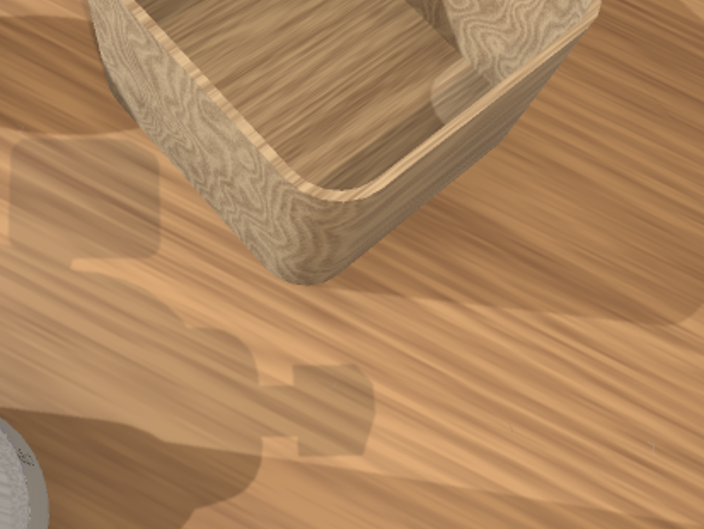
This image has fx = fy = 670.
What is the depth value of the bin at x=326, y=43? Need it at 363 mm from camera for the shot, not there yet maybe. The depth is 307 mm.
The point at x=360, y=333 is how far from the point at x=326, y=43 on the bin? About 134 mm, straight-line.
